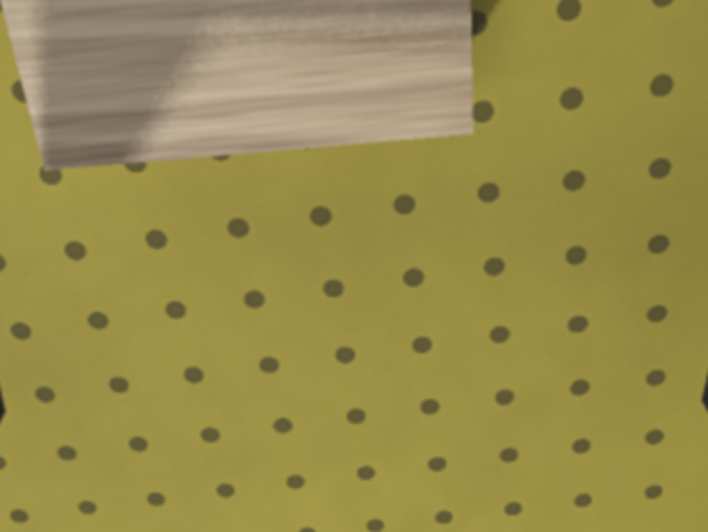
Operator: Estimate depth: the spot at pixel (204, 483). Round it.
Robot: 9 inches
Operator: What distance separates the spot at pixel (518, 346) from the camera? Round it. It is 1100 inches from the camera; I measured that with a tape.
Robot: That 1100 inches doesn't fit this picture. I'd estimate 8 inches.
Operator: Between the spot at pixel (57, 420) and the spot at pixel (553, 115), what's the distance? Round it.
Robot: 5 inches
